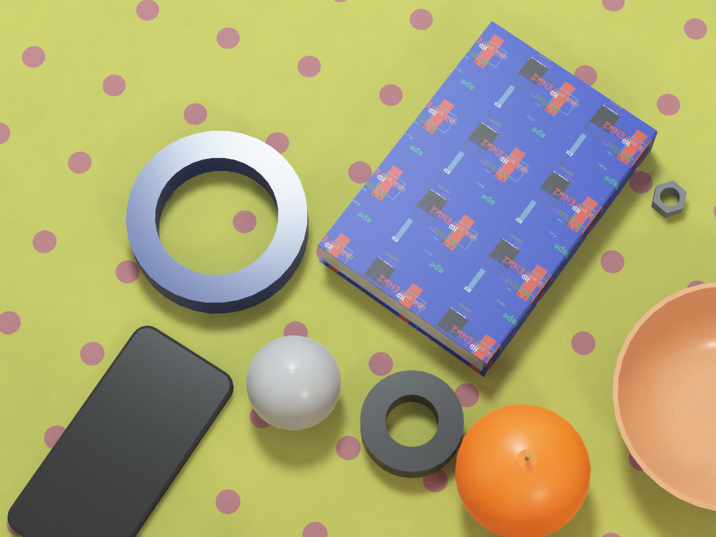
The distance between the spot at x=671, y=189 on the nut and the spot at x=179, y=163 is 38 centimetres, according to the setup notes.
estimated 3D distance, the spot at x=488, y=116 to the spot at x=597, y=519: 31.7 centimetres
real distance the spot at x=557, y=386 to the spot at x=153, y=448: 30.7 centimetres
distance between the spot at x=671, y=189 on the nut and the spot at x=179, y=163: 38 centimetres
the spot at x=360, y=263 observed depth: 151.1 centimetres
